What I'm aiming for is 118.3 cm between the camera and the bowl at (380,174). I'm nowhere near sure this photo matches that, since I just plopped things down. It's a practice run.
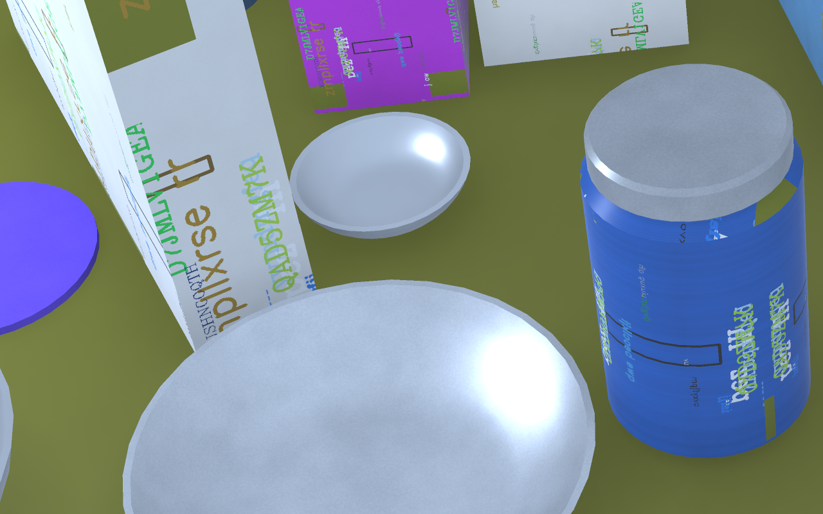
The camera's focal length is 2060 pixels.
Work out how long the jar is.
14.9 cm
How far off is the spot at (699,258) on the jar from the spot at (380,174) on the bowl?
25.4 cm
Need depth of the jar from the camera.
70.5 cm
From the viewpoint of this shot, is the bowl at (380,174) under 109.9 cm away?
yes
